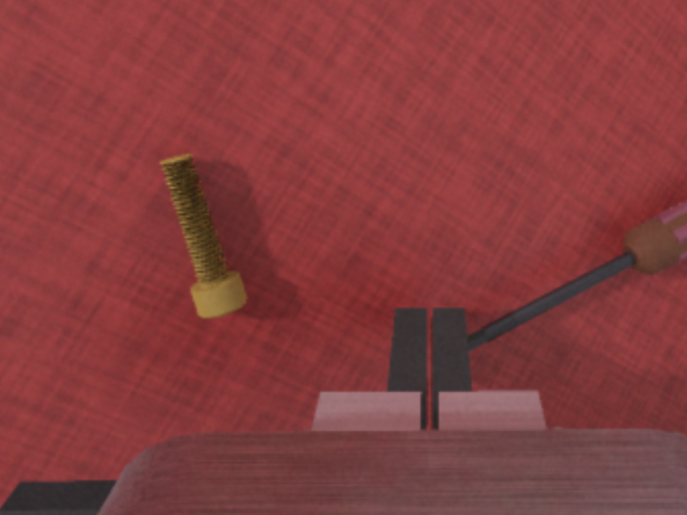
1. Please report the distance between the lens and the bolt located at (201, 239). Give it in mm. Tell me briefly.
Roughly 123 mm.
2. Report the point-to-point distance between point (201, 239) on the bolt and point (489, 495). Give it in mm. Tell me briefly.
Roughly 73 mm in a straight line.
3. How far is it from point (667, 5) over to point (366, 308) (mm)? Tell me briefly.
Roughly 105 mm.
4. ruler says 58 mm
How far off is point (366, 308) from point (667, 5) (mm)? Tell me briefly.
Based on your figure, 58 mm.
